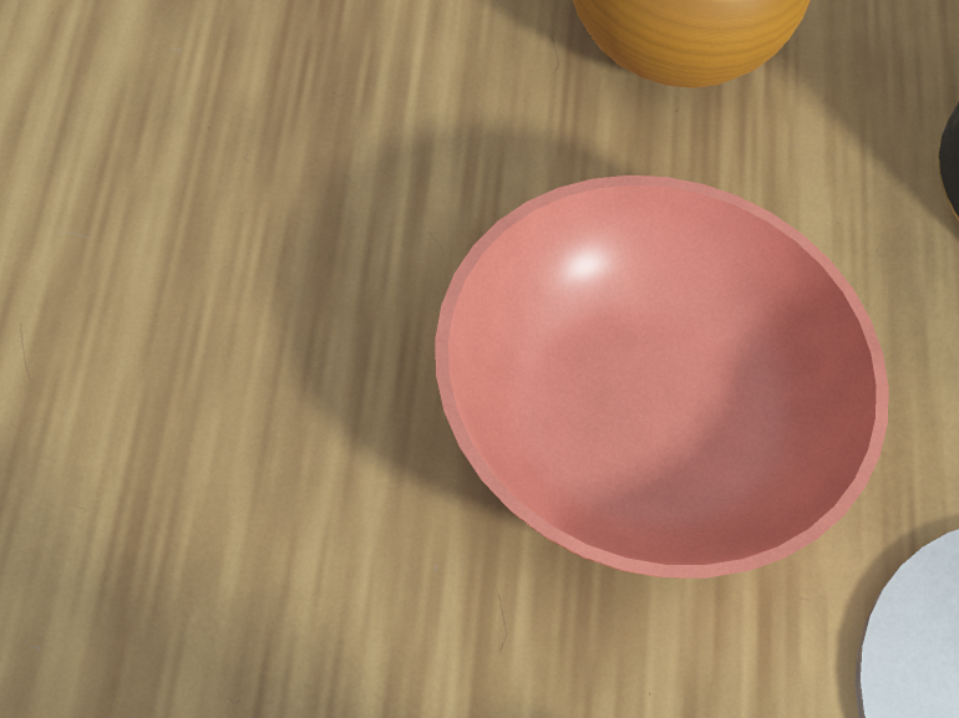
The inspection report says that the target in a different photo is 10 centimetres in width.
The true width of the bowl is 11 centimetres.
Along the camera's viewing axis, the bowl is 40 centimetres out.
